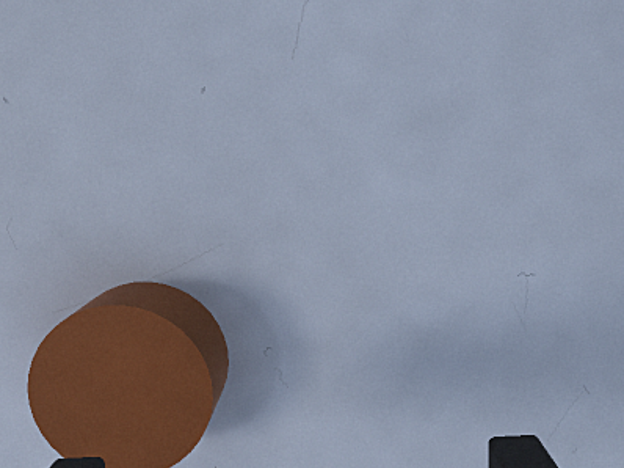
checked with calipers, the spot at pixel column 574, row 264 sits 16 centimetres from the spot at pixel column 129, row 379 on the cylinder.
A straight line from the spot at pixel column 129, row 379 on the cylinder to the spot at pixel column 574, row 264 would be 16 centimetres long.
